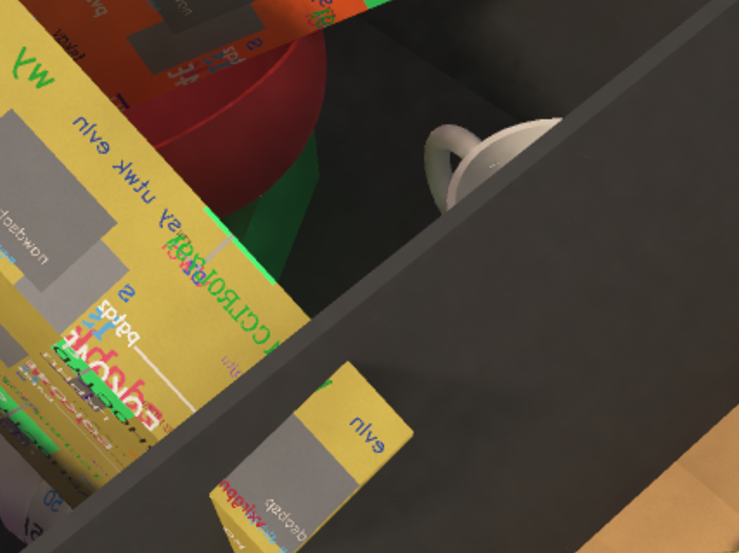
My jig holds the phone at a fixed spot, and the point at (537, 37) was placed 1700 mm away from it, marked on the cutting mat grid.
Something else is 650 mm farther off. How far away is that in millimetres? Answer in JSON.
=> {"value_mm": 2350}
